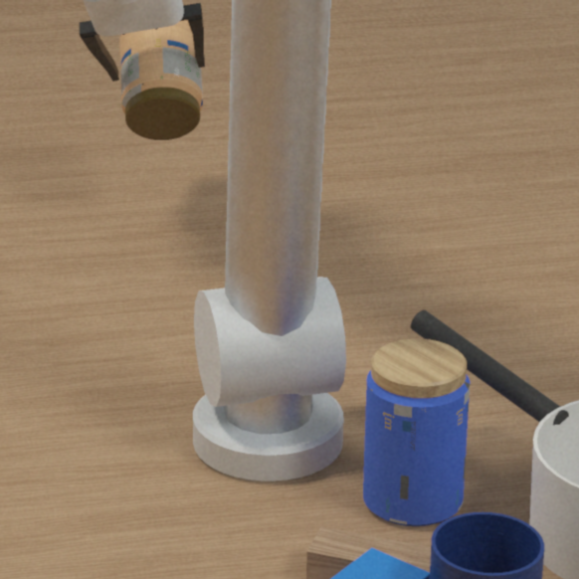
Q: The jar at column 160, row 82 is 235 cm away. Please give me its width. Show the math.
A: Distance ≈ 235.0 cm (from the question)
Opposite edges: (121, 82), (201, 78)
Size in pixels = √((201 - 121)² + (82 - 78)²) = 80 px
Focal length ≈ 2260 px
Real size = distance · size in pixels / focal length = 235.0 · 80 / 2260 = 8.3 cm
